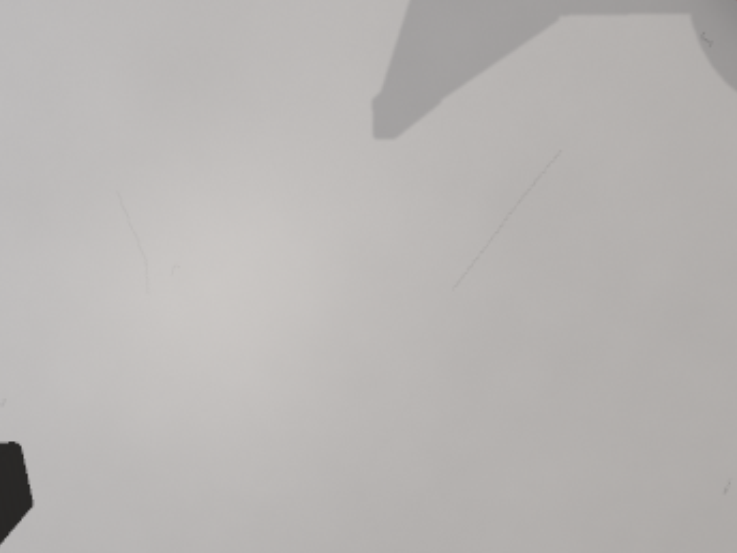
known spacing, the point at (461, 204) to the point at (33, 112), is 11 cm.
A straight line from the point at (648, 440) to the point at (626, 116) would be 8.8 cm long.
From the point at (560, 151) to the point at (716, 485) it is 10.5 cm.
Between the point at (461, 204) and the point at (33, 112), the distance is 11 cm.
